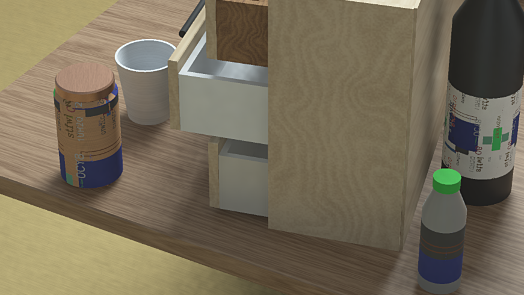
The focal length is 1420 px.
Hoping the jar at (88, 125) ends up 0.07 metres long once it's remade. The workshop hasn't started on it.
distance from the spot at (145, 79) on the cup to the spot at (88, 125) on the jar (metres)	0.15
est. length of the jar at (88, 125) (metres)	0.16
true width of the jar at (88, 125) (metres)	0.08
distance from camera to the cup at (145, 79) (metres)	1.85
